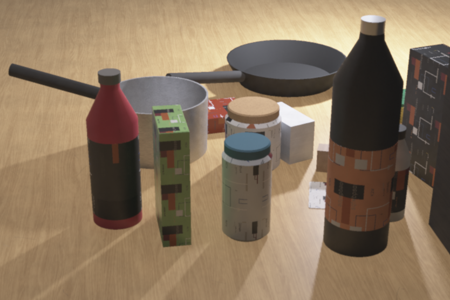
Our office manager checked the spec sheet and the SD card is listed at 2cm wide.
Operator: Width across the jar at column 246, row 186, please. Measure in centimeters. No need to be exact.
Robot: 7cm.
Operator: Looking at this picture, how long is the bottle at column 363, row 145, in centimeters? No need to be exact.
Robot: 32cm.
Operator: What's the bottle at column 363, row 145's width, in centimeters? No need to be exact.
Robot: 9cm.
